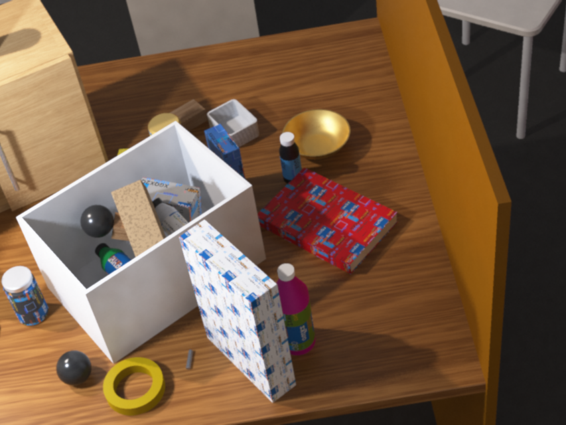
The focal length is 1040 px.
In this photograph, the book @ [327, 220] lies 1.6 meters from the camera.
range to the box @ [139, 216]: 1.5 meters
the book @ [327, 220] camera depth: 1.6 meters
